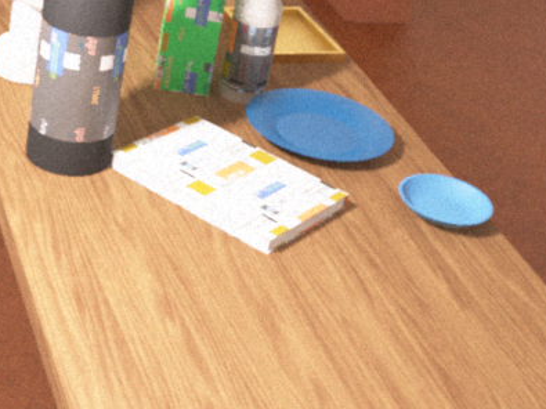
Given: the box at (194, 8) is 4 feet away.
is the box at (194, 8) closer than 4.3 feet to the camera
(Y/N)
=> Y.
